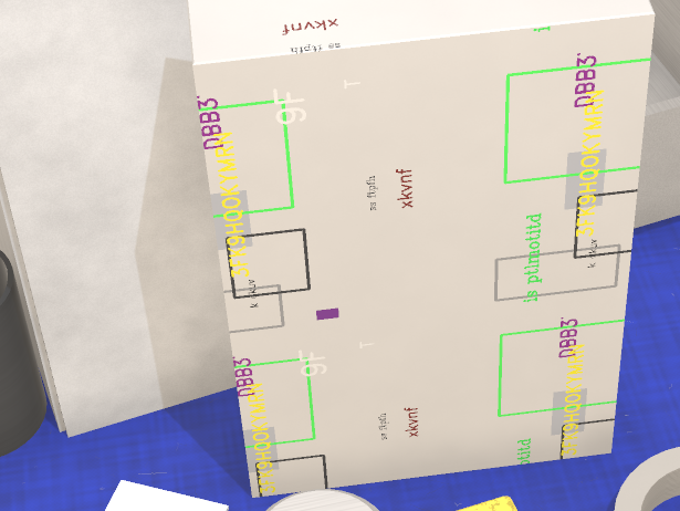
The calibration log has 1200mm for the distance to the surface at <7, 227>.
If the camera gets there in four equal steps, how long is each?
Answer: 300mm
